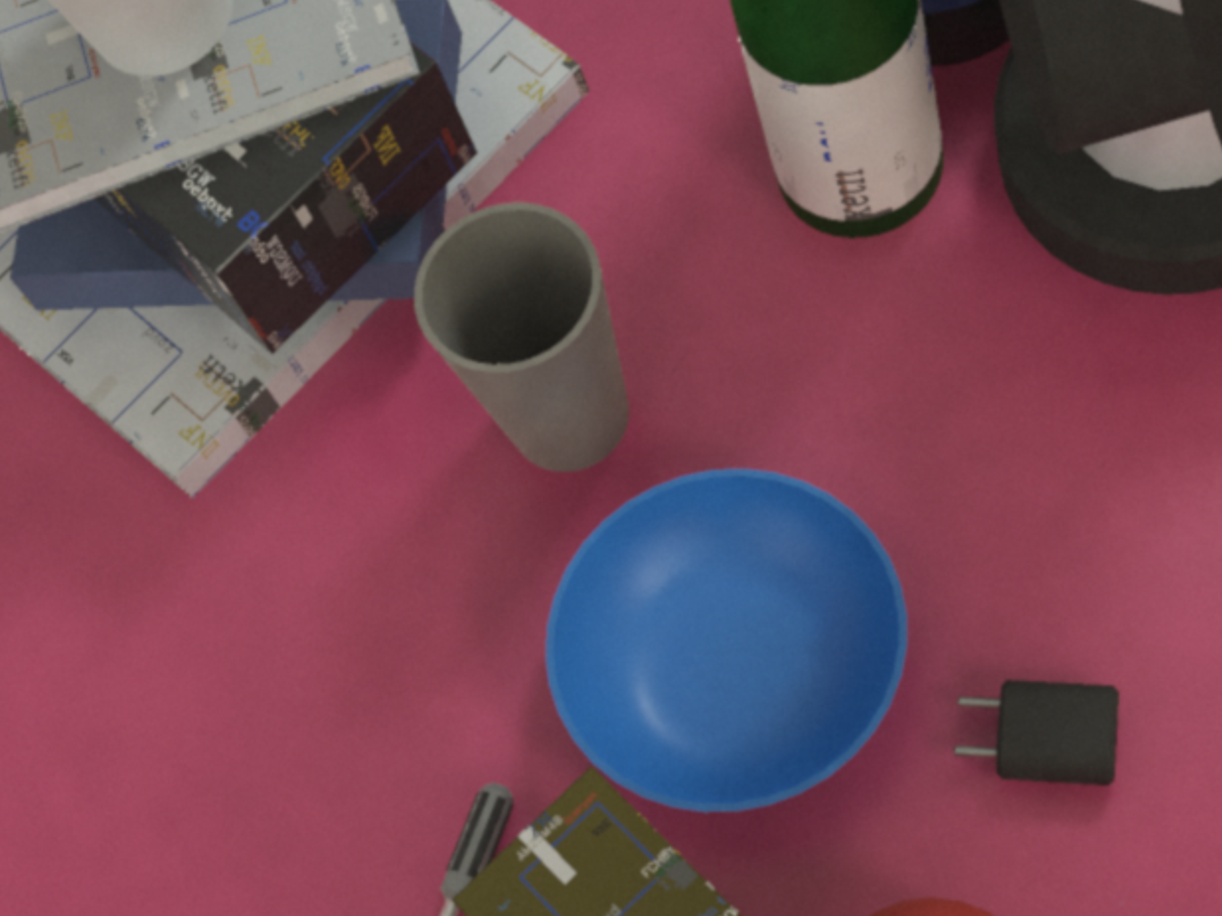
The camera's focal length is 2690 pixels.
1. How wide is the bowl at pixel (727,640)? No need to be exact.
0.13 meters.
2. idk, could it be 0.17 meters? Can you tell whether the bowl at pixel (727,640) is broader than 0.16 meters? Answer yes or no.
No.
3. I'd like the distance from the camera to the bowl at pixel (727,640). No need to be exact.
1.02 meters.
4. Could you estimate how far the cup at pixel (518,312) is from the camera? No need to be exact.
1.04 meters.
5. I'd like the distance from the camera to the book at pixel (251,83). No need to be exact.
1 meter.
